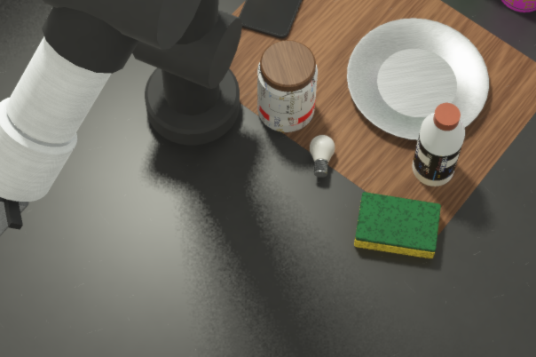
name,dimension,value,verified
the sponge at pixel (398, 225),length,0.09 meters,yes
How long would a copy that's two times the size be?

0.18 meters

